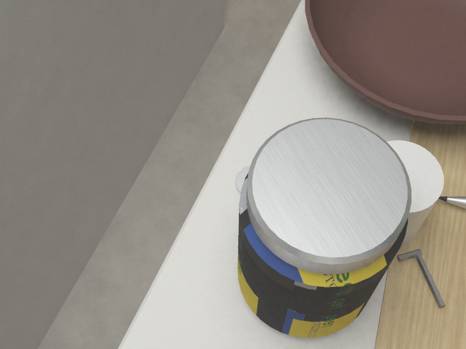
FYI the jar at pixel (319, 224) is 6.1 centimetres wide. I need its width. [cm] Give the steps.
Real size = 6.1 cm, as given
There's nothing to calculate: the width is 6.1 cm.
